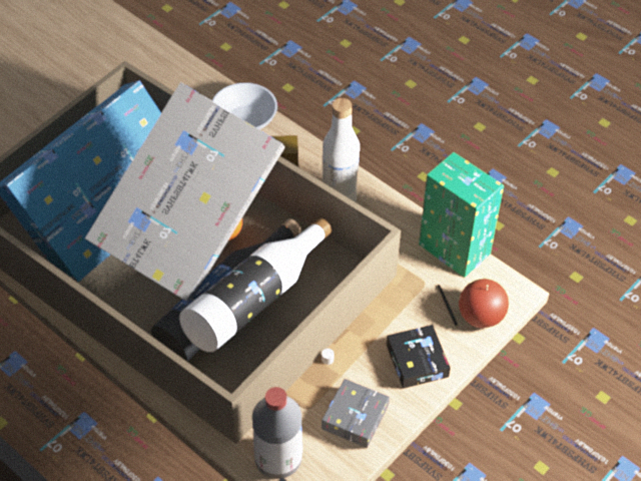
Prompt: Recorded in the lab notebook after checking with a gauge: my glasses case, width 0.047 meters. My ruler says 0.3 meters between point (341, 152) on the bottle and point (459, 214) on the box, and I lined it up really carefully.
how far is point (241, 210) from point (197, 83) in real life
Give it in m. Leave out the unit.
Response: 0.7

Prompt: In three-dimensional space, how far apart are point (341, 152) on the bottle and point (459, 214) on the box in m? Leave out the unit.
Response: 0.3

